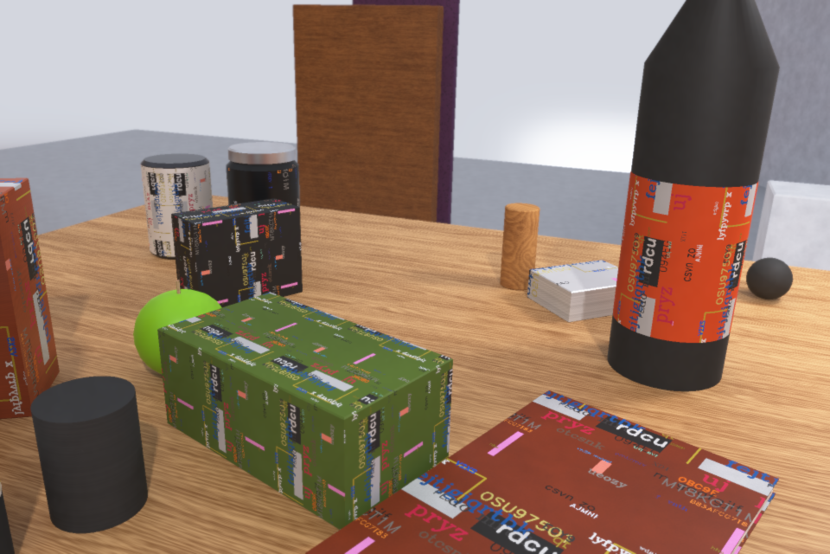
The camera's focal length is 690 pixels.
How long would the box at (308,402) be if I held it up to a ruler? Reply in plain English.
18.9 cm, roughly.
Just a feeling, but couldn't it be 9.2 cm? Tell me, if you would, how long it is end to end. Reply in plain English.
Probably 18.9 cm.
